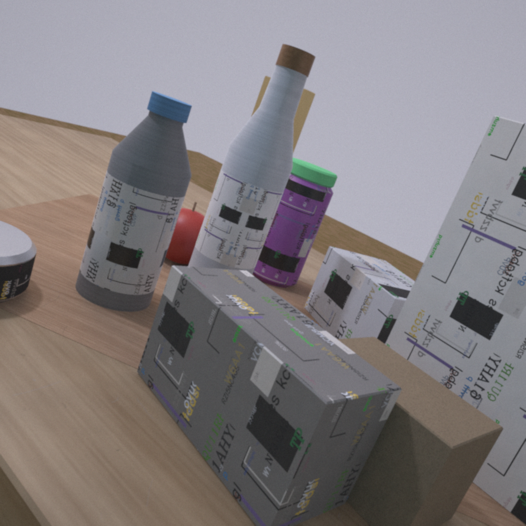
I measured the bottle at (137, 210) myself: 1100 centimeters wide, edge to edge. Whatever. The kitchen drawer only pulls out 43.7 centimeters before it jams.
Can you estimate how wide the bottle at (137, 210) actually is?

1100 centimeters can't be right. It looks like about 5.8 centimeters.

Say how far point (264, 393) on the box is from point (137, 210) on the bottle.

~18.4 centimeters

